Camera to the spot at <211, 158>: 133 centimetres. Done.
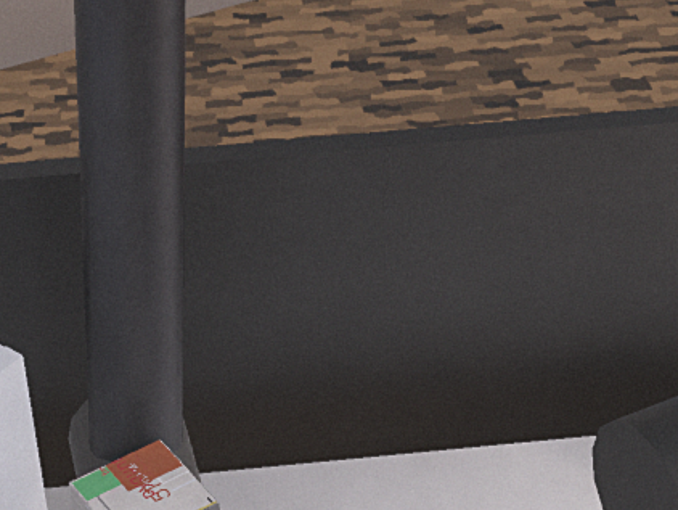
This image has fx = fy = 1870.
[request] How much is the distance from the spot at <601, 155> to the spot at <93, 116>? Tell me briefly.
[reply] The 3D distance between the spot at <601, 155> and the spot at <93, 116> comes to 45.6 centimetres.
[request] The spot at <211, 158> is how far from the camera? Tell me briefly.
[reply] Relative to the camera, the spot at <211, 158> sits at a depth of 133 centimetres.
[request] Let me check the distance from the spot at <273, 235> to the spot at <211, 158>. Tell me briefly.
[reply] The Euclidean distance from the spot at <273, 235> to the spot at <211, 158> measures 8.2 centimetres.
